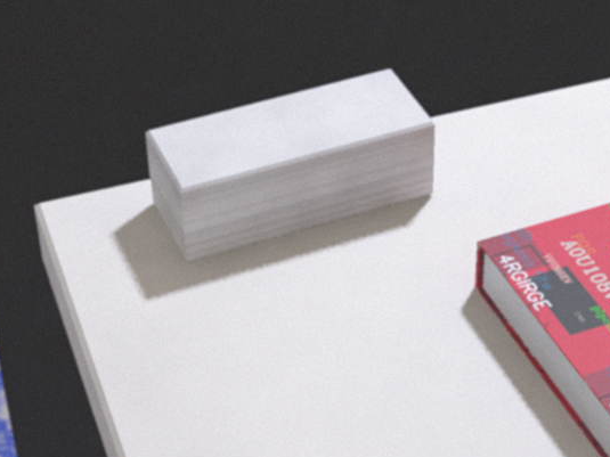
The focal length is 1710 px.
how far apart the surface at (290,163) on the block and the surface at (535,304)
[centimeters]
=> The straight-line distance between the surface at (290,163) on the block and the surface at (535,304) is 10.2 centimeters.
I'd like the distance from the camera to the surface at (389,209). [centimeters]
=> The distance from the camera to the surface at (389,209) is 62.4 centimeters.
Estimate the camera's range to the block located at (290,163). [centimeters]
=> The camera is separated from the block located at (290,163) by 59.3 centimeters.
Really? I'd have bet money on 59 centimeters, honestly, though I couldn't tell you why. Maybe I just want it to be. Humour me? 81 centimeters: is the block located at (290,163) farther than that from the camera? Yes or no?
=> no
